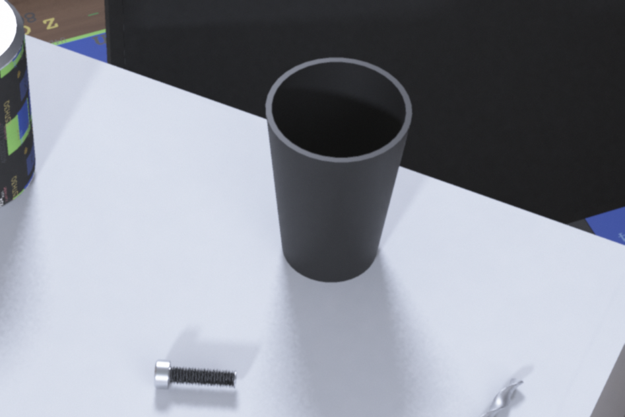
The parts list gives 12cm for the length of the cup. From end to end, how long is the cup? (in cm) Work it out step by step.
Real size = 12.0 cm, as given
There's nothing to calculate: the length is 12.0 cm.
